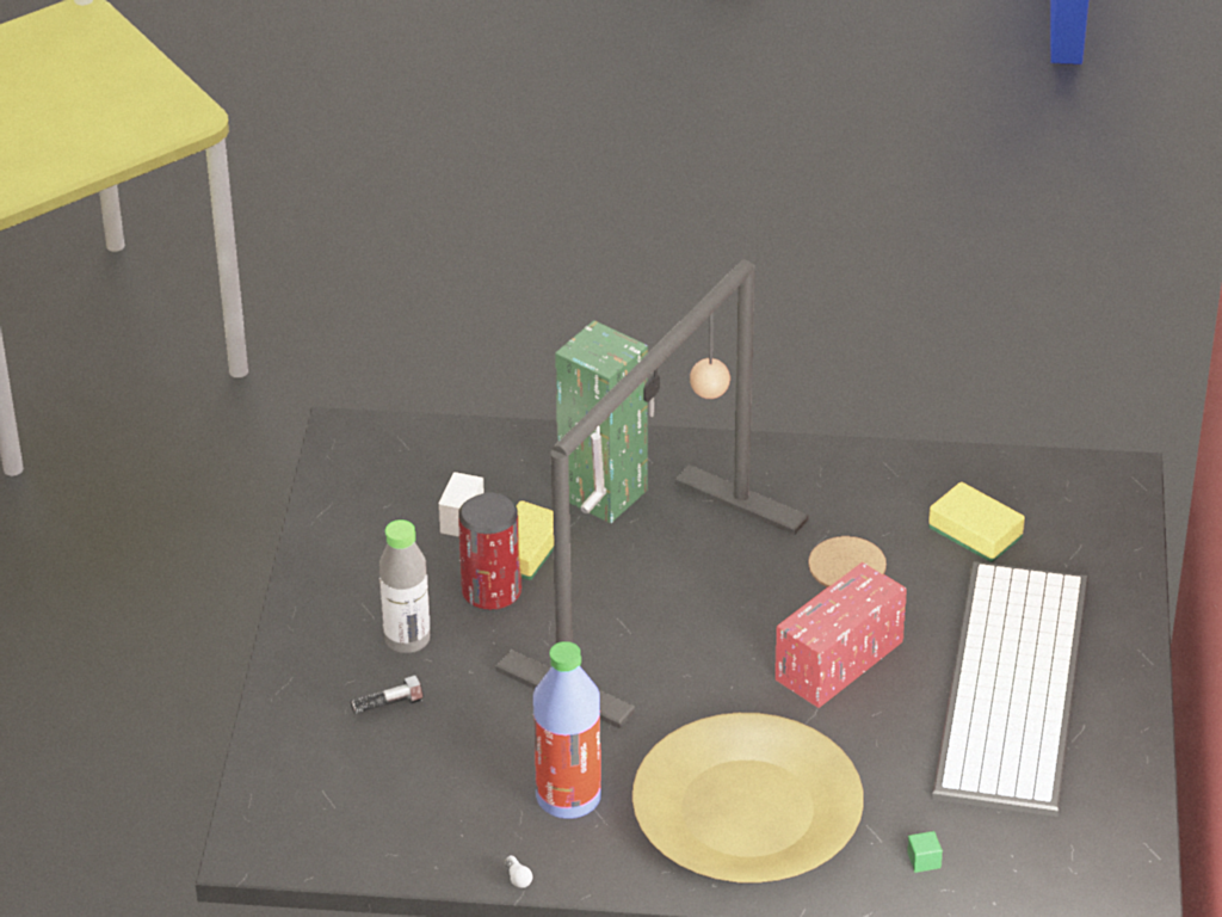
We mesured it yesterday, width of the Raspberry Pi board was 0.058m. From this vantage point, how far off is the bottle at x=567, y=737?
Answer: Approximately 3.46m.
